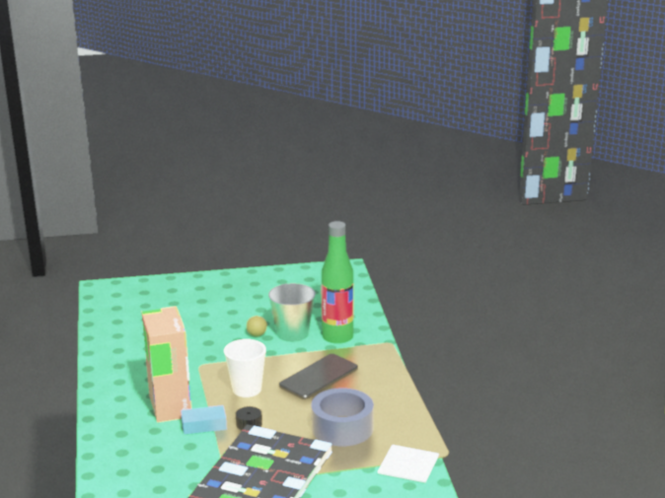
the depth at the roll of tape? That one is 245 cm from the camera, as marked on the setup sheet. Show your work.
Depth ≈ 245.0 cm (your figure)
So the depth is 245.0 cm.
